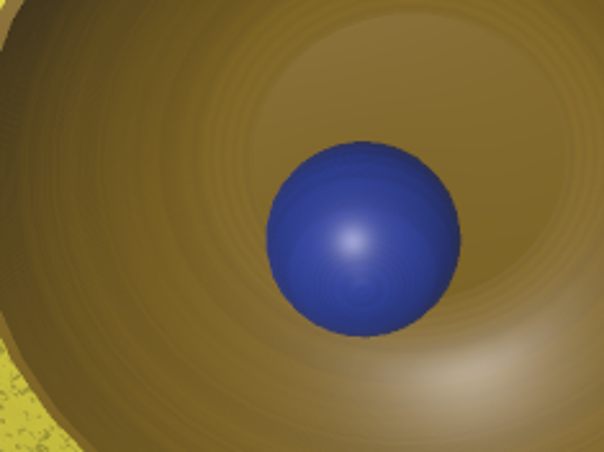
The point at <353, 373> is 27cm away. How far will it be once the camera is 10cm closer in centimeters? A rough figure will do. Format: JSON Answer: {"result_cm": 17}
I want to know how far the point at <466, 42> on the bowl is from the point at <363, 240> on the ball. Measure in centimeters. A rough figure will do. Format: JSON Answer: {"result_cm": 7}
